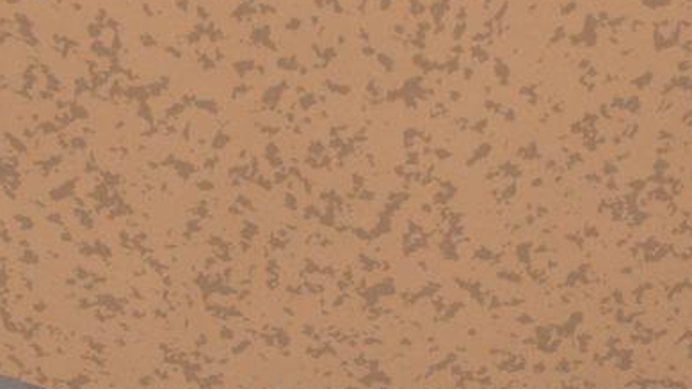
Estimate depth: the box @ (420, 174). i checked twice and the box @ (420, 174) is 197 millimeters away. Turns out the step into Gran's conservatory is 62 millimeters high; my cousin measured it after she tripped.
197 millimeters.
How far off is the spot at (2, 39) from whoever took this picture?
186 millimeters.
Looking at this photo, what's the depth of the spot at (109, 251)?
208 millimeters.
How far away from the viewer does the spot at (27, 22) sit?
184 millimeters.
